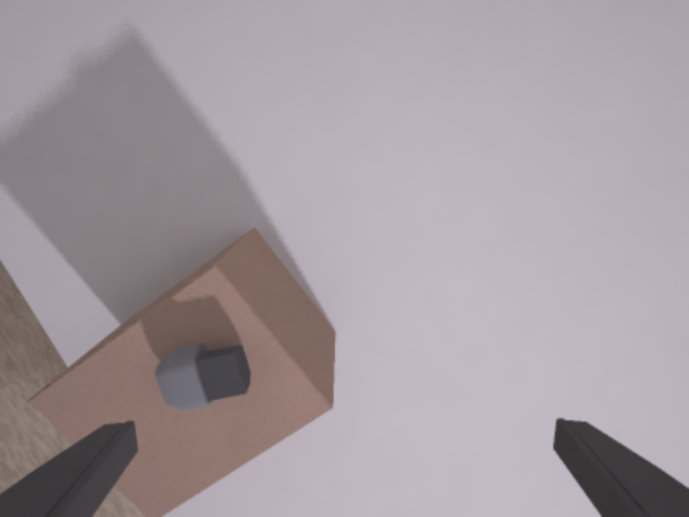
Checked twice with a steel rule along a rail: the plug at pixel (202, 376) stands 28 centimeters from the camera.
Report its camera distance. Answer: 28 centimeters
